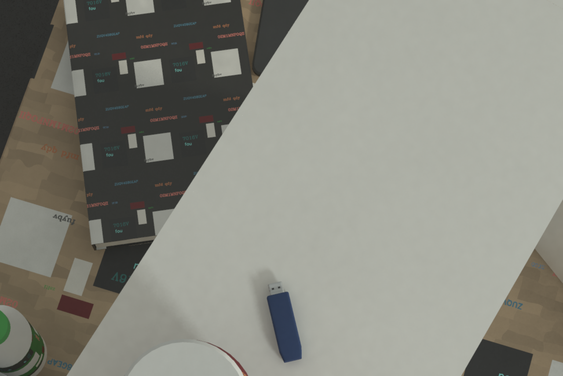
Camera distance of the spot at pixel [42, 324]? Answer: 53.5 inches
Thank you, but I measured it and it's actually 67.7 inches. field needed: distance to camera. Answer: 67.7 inches
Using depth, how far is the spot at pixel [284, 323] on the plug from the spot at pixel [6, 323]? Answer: 20.8 inches
